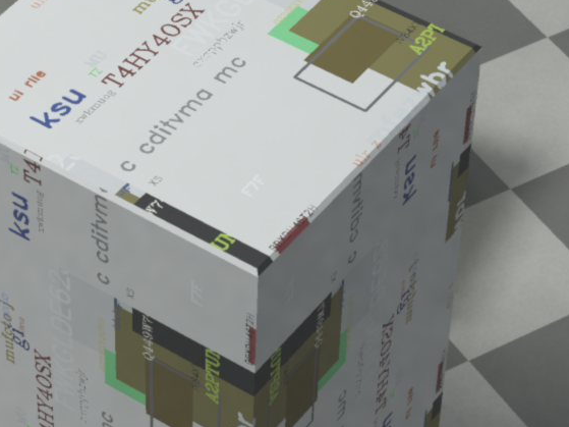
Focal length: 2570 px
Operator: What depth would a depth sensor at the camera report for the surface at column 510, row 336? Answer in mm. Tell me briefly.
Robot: Maybe 577 millimeters.
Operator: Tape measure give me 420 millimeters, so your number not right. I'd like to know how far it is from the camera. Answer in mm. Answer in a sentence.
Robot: It's 420 millimeters away.
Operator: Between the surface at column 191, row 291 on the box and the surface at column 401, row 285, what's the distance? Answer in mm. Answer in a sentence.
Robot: I get 42 millimeters.
